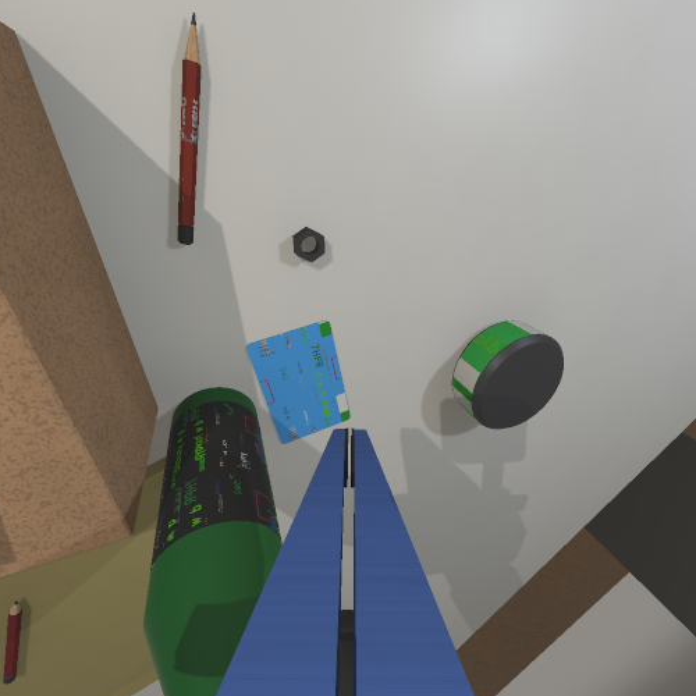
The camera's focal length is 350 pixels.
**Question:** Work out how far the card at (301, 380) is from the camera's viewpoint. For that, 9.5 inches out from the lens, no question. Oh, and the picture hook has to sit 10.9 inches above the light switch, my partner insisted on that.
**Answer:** 9.5 inches from the camera.

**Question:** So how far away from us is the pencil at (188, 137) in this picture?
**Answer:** It's 6.1 inches away.

